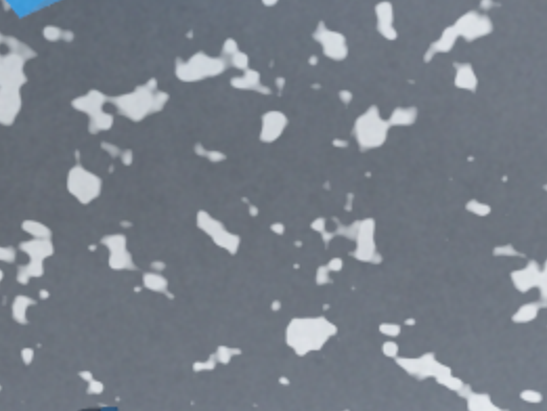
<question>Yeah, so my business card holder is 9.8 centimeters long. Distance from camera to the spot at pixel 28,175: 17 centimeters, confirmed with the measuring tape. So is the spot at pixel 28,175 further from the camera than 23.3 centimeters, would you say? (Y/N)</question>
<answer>N</answer>
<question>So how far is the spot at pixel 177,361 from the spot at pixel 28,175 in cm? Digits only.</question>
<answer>5.2</answer>
